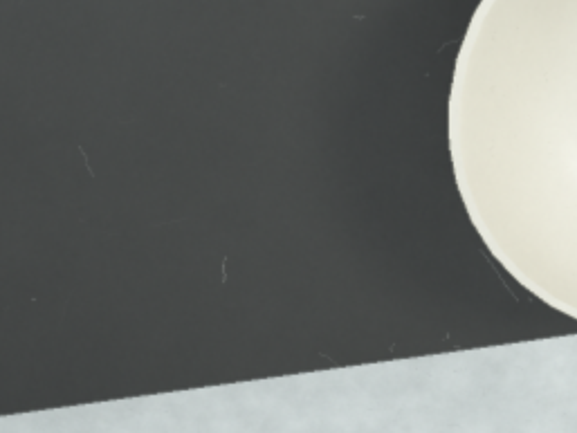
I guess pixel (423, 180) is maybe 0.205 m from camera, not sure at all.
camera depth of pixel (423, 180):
0.334 m
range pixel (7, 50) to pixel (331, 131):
0.118 m
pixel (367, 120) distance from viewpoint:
0.327 m
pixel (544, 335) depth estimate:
0.353 m
